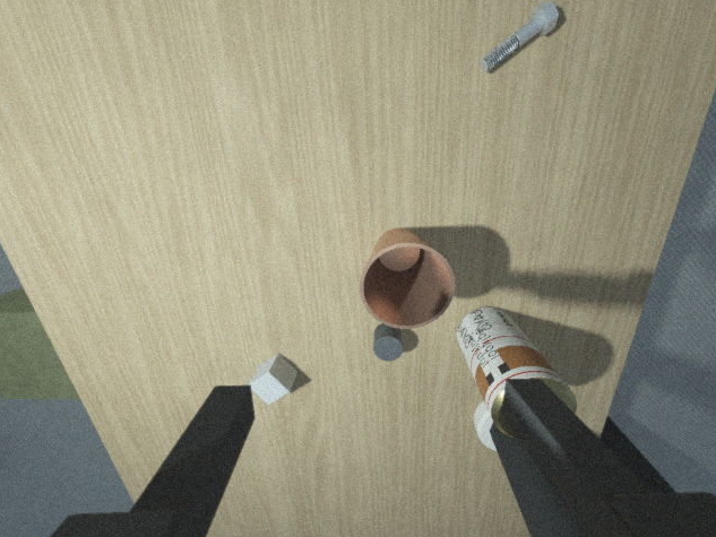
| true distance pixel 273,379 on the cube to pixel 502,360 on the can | 25 cm |
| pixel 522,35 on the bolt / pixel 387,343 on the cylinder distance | 30 cm |
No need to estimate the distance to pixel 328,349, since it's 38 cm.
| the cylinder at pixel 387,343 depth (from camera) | 33 cm |
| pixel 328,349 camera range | 38 cm |
